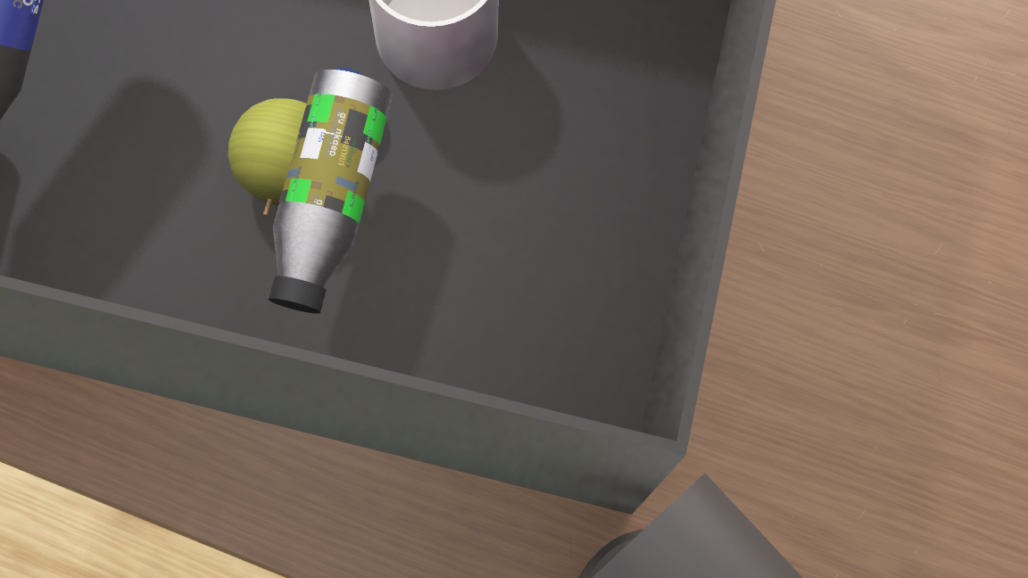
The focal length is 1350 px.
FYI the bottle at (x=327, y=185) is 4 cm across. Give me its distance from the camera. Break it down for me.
Actual size = 4.0 cm, as given
Endpoints: (286, 181), (364, 202)
Size in the image = √((364 - 286)² + (202 - 181)²) = 81 px
Distance = focal length · actual size / size in the image = 1350 · 4.0 / 81 = 66.7 cm
